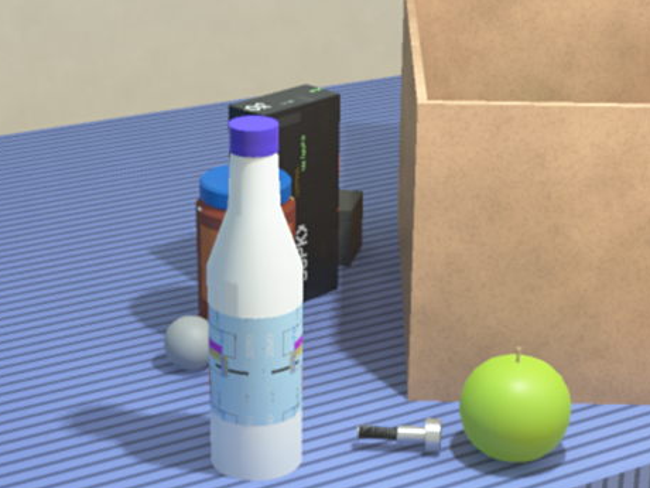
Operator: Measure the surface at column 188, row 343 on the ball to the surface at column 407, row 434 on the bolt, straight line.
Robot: Approx. 189 mm
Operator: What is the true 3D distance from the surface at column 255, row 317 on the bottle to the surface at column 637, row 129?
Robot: Approx. 286 mm
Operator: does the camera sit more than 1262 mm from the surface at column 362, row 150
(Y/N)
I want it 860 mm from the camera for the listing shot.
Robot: Y
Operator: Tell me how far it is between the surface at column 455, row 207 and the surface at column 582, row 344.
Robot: Approx. 137 mm
